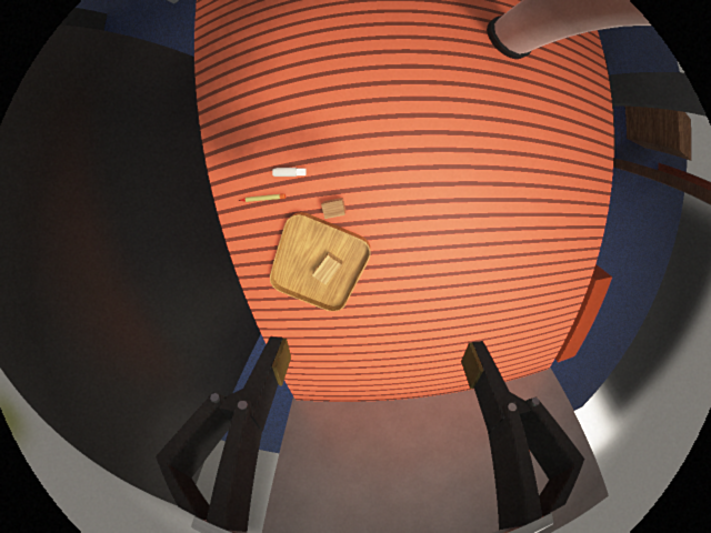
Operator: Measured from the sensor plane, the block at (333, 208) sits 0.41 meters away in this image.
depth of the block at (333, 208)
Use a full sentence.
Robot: In camera coordinates, the block at (333, 208) has a depth of 0.41 meters.
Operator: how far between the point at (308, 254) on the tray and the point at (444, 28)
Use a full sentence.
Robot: Between the point at (308, 254) on the tray and the point at (444, 28), the distance is 0.536 meters.
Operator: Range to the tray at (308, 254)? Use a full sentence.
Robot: The range from the camera to the tray at (308, 254) is 0.48 meters.
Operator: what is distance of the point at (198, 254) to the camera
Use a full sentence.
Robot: The distance from the camera to the point at (198, 254) is 0.728 meters.
